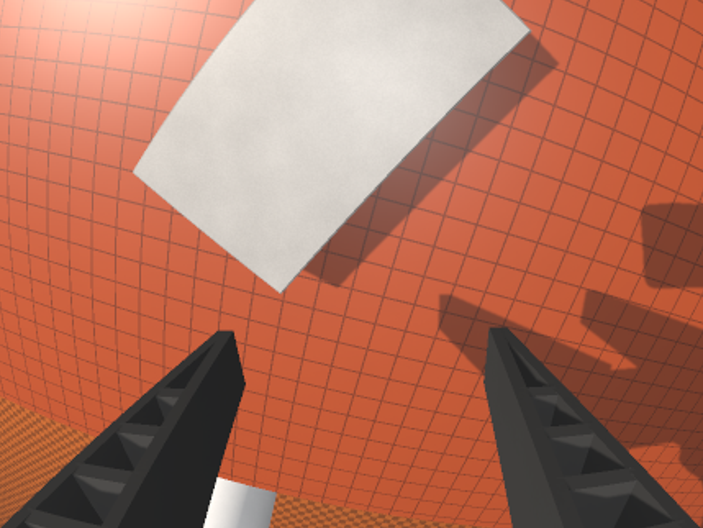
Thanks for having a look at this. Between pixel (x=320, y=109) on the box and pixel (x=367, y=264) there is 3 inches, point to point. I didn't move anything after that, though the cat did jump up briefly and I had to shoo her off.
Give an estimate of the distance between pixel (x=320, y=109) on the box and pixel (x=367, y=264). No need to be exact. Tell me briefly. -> 3 inches
